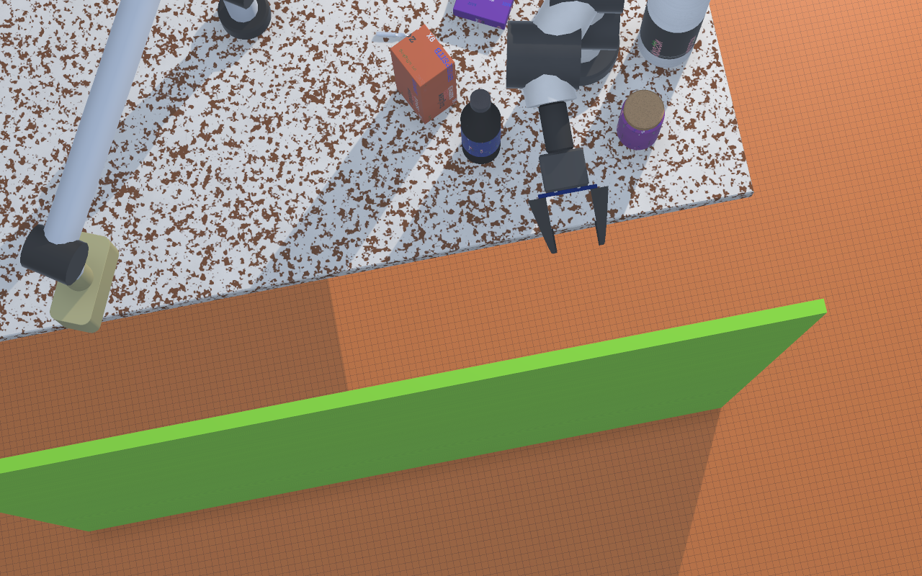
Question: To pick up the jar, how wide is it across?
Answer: I'd estimate 0.06 meters.

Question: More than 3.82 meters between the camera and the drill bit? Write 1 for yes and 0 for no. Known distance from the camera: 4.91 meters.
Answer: 1

